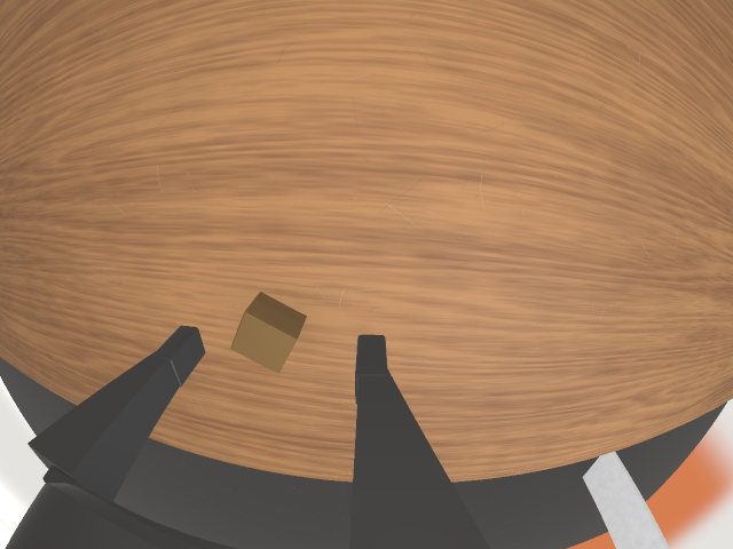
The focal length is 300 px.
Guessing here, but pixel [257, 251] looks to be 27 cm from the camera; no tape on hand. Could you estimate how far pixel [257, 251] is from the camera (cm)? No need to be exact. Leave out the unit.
14

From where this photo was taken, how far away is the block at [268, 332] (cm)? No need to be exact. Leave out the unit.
13

